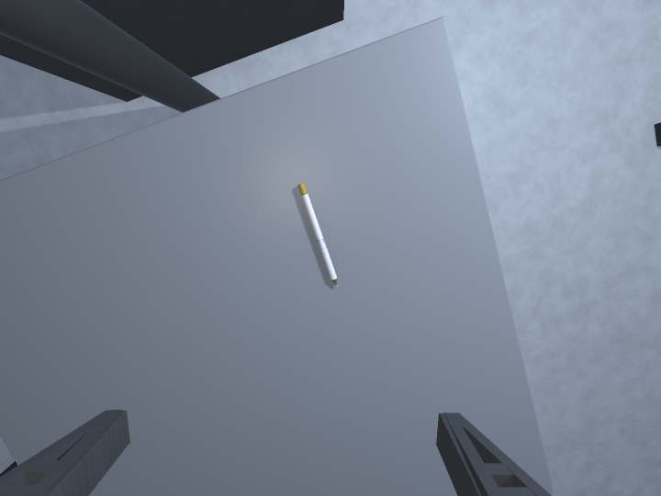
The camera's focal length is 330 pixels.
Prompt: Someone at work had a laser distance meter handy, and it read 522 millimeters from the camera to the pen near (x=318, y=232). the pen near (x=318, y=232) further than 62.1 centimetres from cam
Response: No

